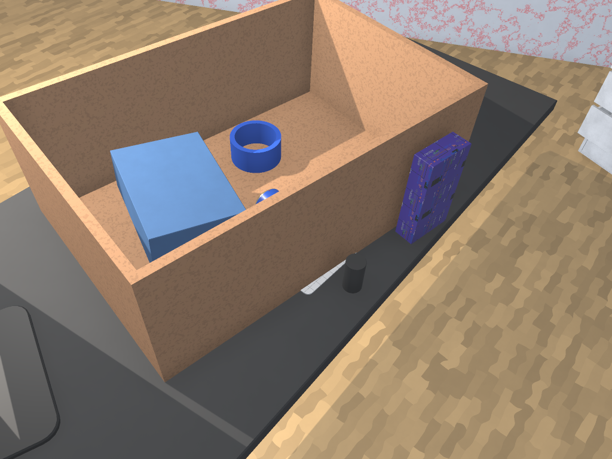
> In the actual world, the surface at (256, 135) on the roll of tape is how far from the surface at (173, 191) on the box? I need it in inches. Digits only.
12
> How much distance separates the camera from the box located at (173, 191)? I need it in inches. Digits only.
30.3
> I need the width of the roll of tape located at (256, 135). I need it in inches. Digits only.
3.5
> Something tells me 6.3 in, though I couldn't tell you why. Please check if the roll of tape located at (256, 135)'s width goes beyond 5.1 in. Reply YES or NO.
NO
